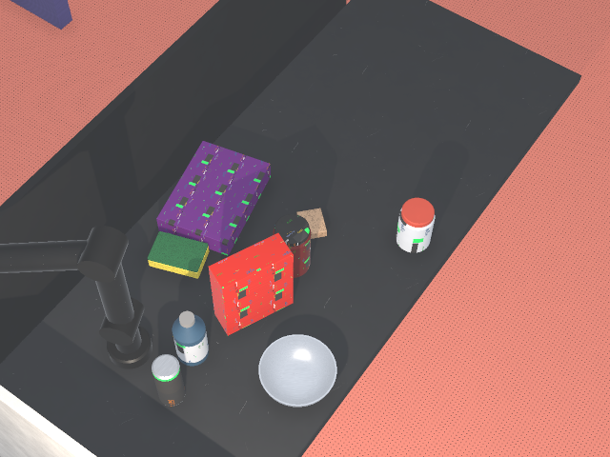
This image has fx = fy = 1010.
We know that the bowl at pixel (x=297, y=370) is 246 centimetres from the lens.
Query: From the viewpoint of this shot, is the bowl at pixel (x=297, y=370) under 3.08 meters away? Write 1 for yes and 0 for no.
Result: 1
